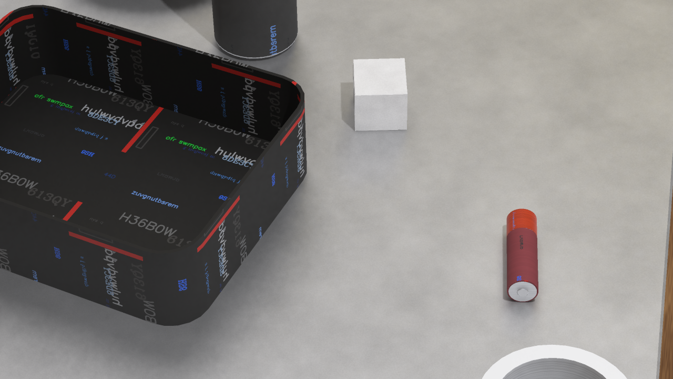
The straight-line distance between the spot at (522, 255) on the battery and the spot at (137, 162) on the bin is 0.3 m.
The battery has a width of 0.02 m.
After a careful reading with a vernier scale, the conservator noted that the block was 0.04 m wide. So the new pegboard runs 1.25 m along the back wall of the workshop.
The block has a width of 0.04 m.
